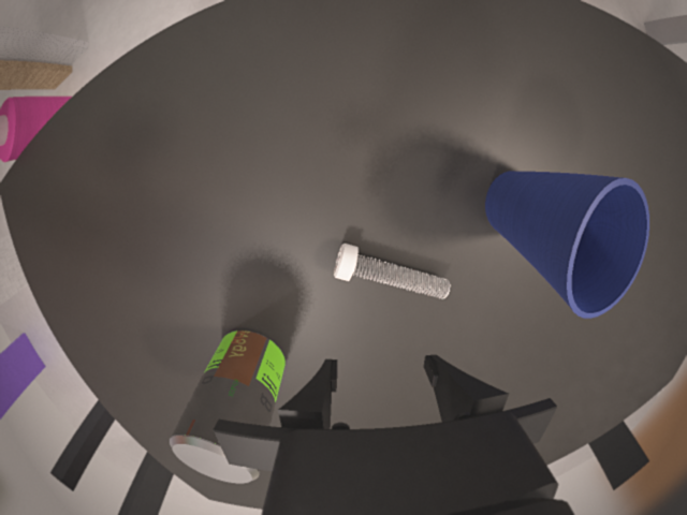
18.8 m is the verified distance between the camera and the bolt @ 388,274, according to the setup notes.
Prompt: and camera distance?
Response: I think there's been a mix-up: it looks like 18.8 cm, not 18.8 m.

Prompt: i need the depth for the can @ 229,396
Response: 15.9 cm.

